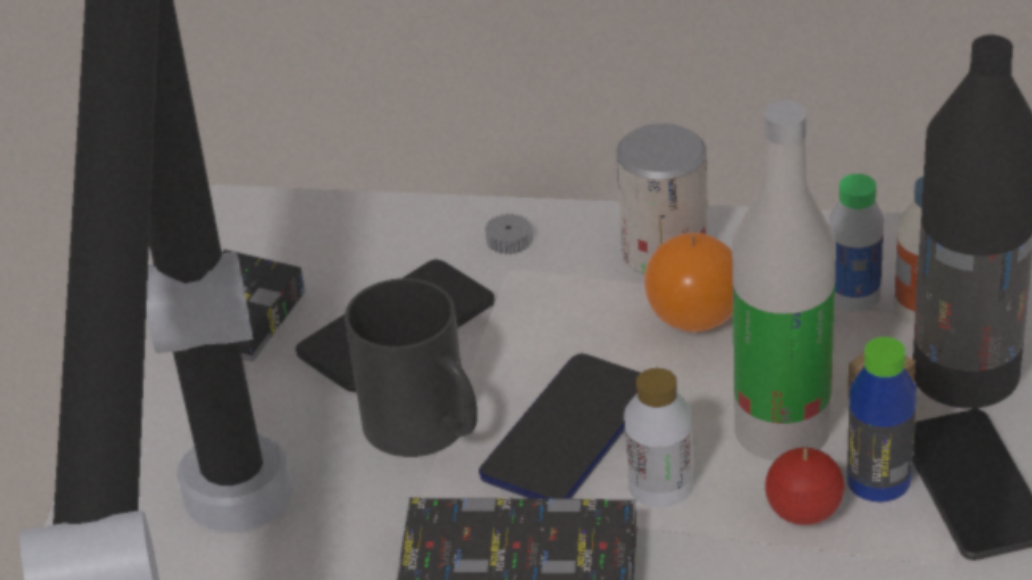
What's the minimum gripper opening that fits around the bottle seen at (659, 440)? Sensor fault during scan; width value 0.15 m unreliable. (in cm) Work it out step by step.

Depth ≈ 184.8 cm
Edge pixels: (625, 438), (691, 436)
Size in the image = √((691 − 625)² + (438 − 436)²) = 66 px
Focal length ≈ 2480 px
True size = depth × size in the image ÷ focal length = 184.8 × 66 ÷ 2480 = 4.9 cm
